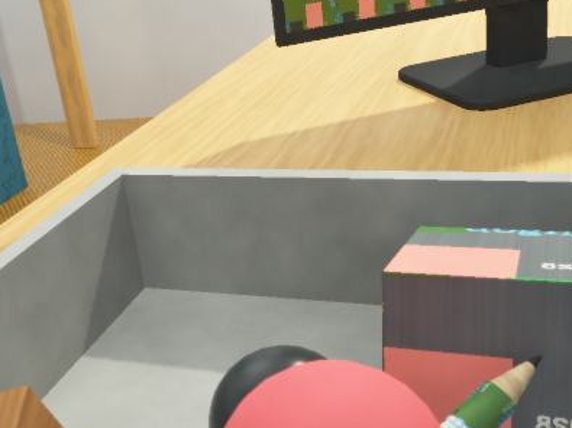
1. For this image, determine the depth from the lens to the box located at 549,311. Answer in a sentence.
The box located at 549,311 is at a depth of 0.263 meters.
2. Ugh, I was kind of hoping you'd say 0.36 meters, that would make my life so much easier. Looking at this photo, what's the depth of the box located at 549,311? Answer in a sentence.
The range from the camera to the box located at 549,311 is 0.263 meters.
